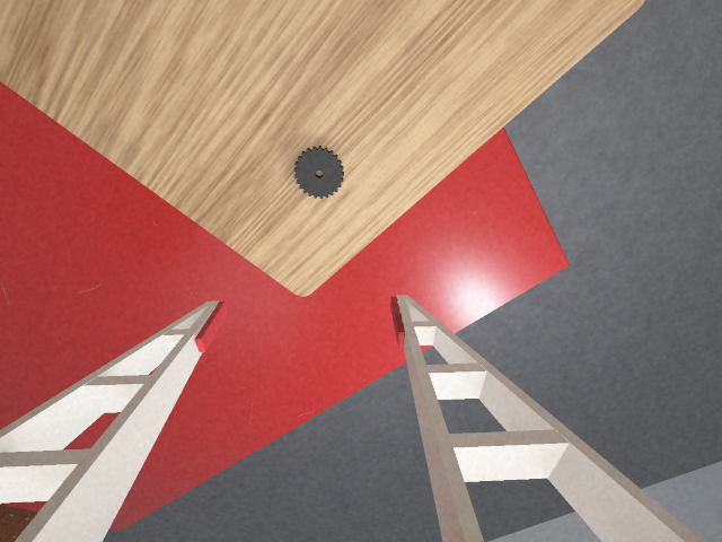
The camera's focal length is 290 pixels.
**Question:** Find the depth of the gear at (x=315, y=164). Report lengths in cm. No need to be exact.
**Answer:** 28

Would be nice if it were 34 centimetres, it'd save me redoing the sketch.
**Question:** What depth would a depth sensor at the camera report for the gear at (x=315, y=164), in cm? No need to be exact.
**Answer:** 28

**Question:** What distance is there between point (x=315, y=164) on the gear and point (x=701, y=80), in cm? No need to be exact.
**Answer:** 156

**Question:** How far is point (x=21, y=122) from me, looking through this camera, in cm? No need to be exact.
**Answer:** 26

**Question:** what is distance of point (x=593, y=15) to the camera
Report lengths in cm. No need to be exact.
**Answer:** 25

